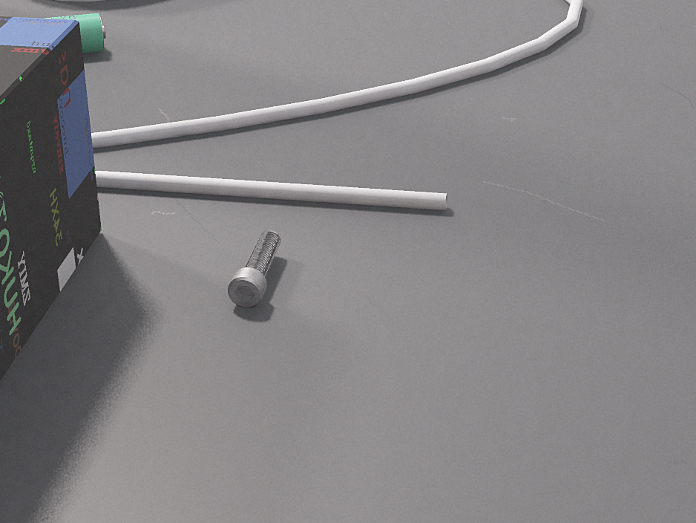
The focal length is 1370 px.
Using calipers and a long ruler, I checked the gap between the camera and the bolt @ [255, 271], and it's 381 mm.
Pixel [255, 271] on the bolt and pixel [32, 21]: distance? 95 mm
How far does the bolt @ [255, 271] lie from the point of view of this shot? 381 mm
